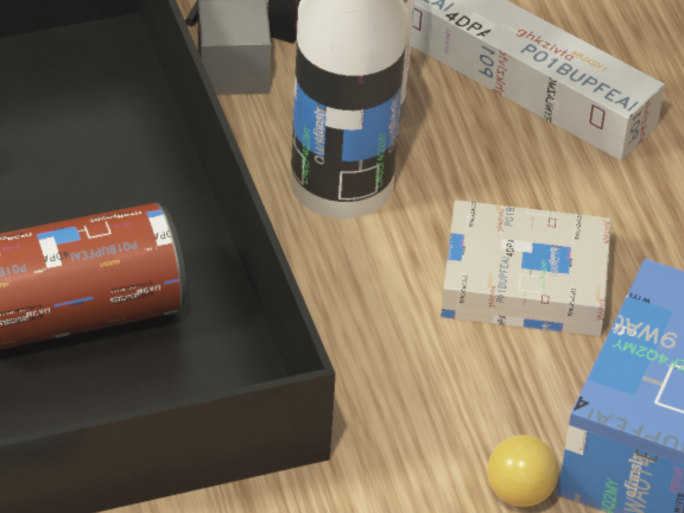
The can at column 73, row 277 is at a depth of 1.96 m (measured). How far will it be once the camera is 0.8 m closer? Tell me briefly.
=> That would be 1.16 m.
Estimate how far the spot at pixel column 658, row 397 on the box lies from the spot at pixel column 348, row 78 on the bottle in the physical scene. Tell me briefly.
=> I get 0.34 m.
